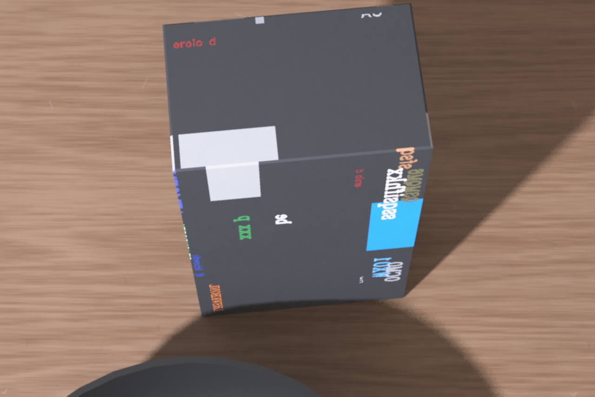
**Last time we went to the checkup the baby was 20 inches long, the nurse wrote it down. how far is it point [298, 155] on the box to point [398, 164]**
Roughly 1.5 inches.

